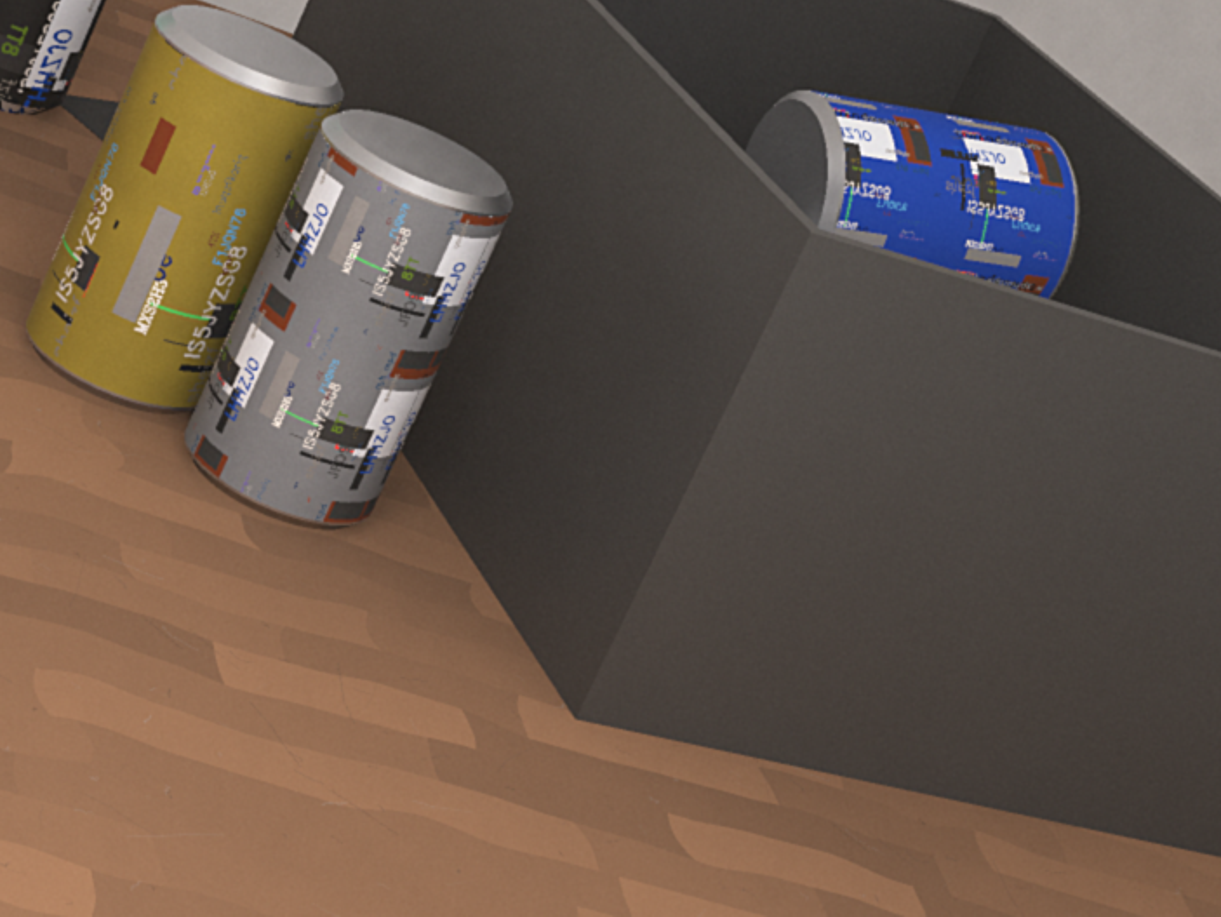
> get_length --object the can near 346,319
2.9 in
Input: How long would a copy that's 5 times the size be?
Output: 14.5 in.
